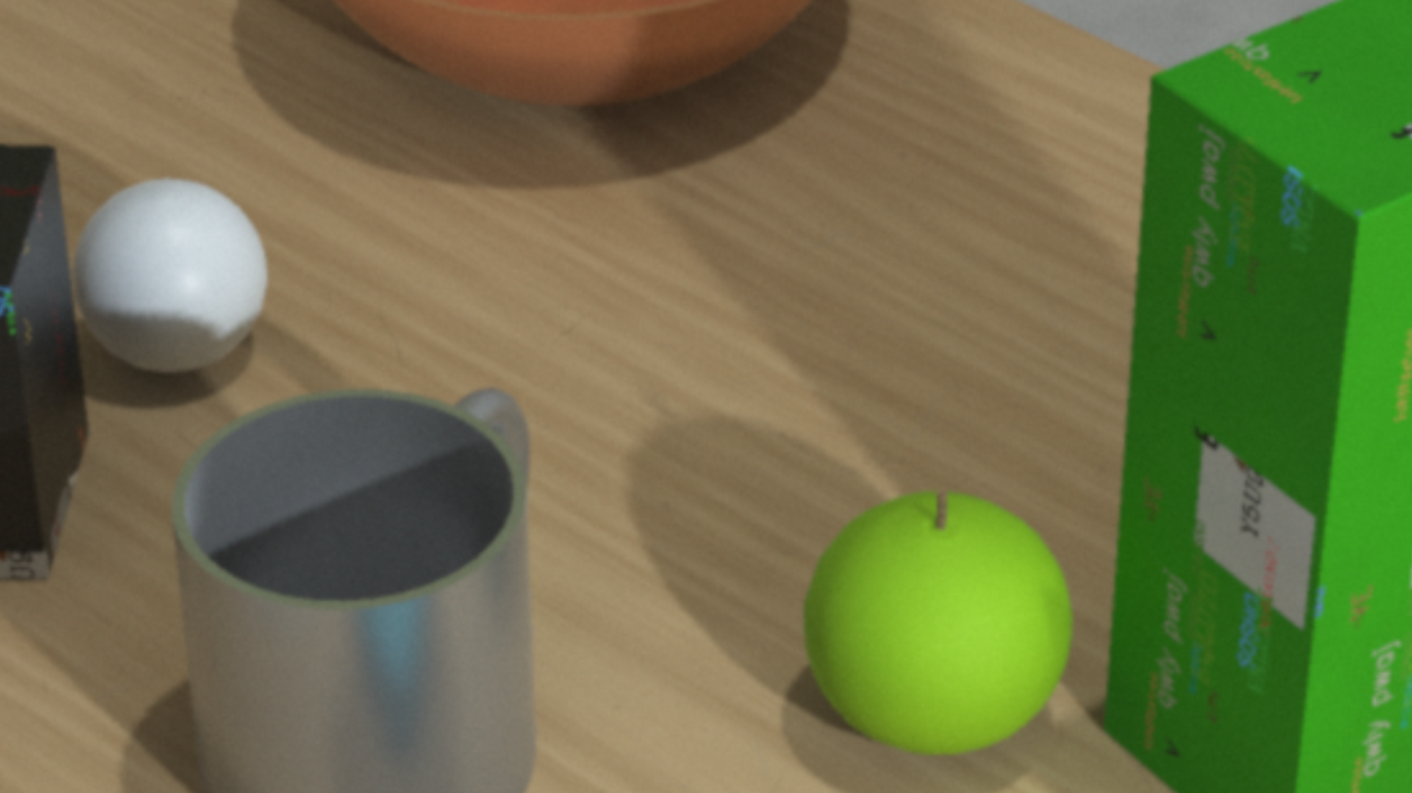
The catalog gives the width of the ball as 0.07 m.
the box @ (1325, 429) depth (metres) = 1.26
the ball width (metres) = 0.07
